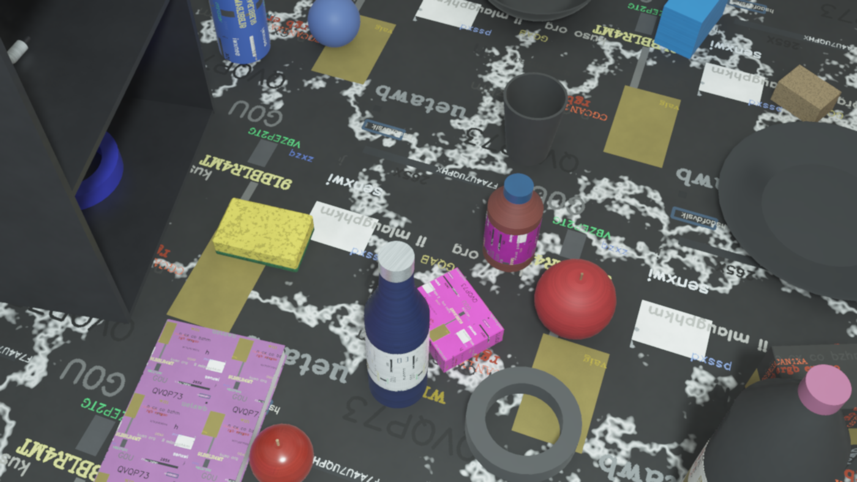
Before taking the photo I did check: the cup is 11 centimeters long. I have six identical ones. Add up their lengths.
That comes to 66 centimeters.
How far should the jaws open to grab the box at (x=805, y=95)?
7.2 centimeters wide.
